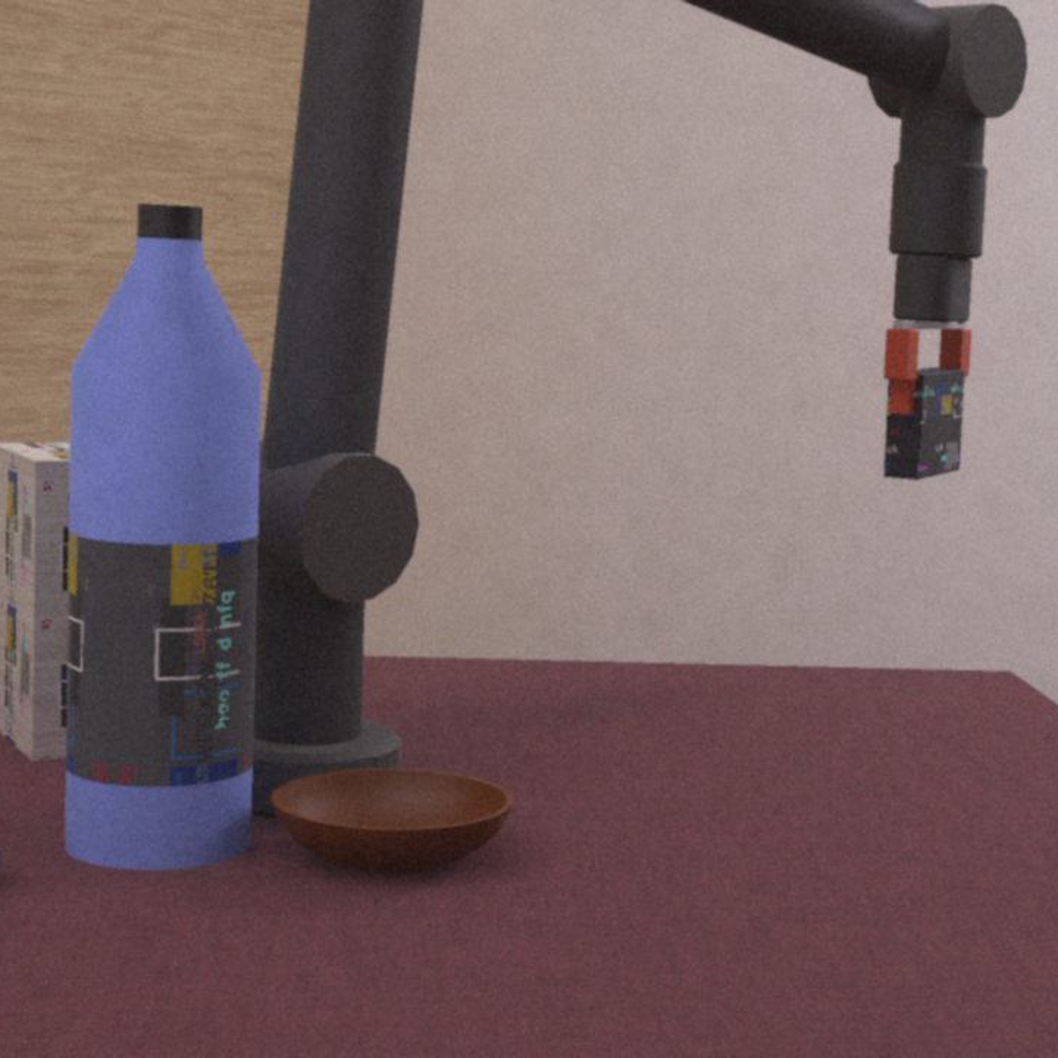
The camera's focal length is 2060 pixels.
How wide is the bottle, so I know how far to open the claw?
3.4 inches
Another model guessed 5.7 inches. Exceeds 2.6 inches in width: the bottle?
yes
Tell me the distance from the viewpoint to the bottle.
37.6 inches
